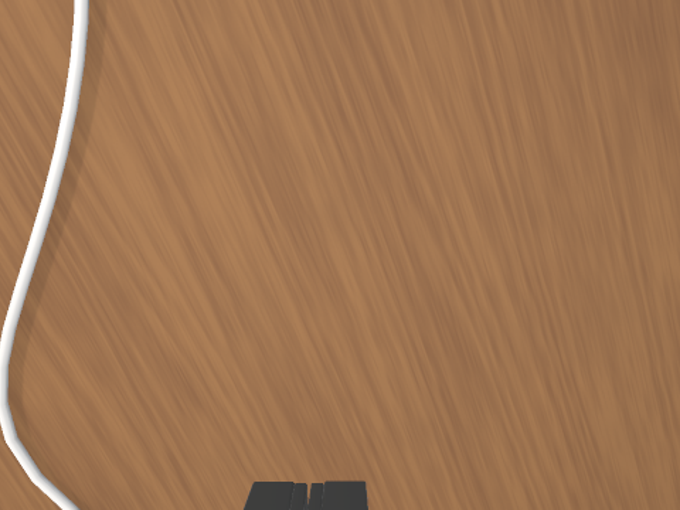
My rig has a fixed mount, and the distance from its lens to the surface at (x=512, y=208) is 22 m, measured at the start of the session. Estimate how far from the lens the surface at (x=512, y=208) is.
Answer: 22 m can't be right. It looks like about 22.5 cm.
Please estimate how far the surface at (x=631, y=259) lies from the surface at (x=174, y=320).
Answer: 22.1 cm
